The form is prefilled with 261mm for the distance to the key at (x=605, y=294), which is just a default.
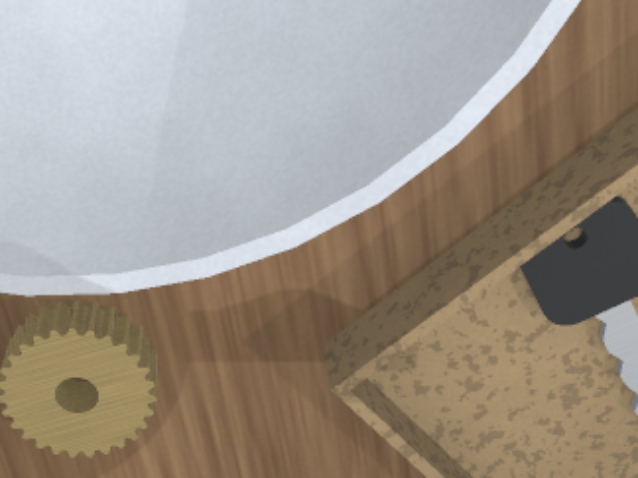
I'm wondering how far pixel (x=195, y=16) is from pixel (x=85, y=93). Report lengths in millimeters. 20
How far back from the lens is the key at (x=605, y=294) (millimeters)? 189
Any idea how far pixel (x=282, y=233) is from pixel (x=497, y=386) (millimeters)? 76
